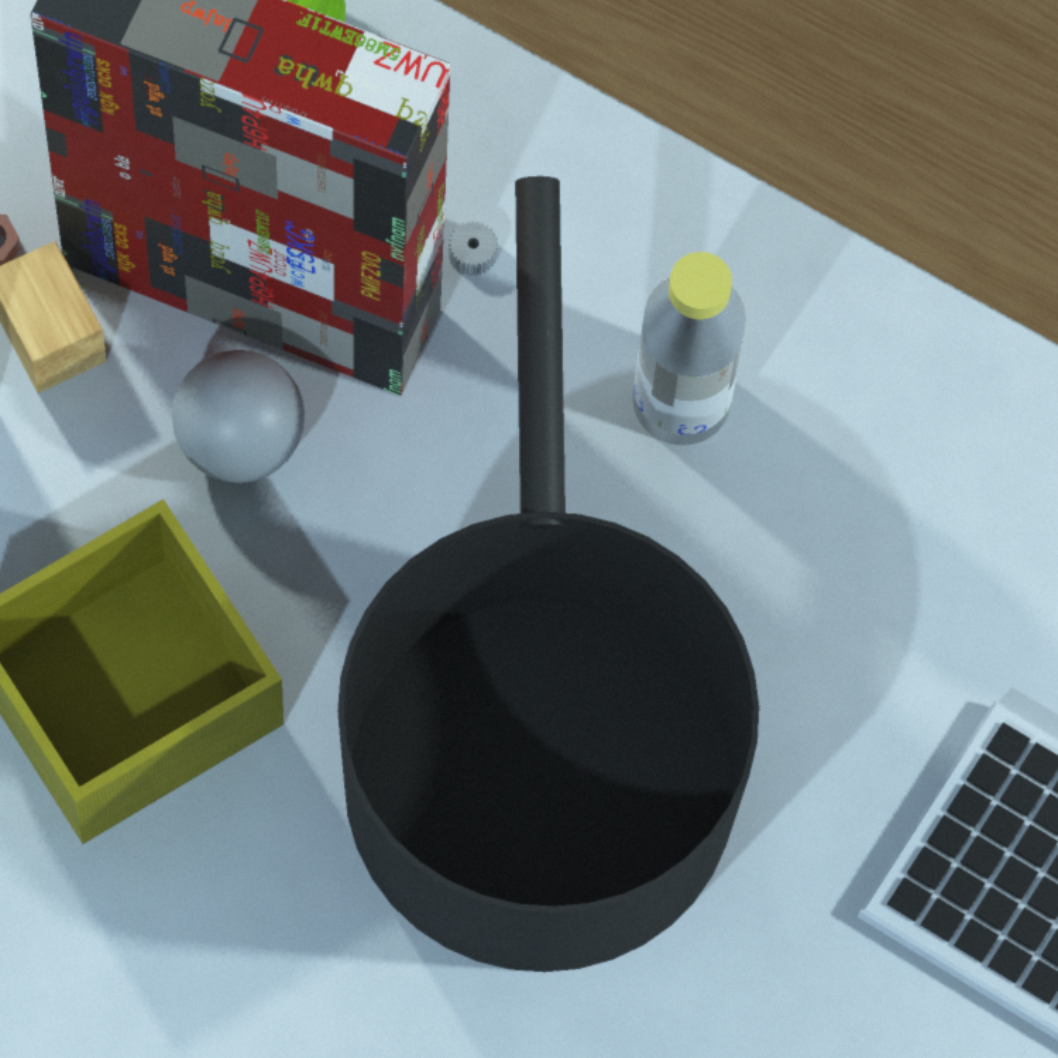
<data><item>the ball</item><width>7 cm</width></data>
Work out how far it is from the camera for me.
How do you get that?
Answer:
Actual size ≈ 7.0 cm (from the question)
Endpoints: (172, 416), (303, 416)
Size in pixels = 303 - 172 = 131 px
Focal length ≈ 5060 px
Depth = focal length * actual size / size in pixels = 5060 * 7.0 / 131 = 270.4 cm
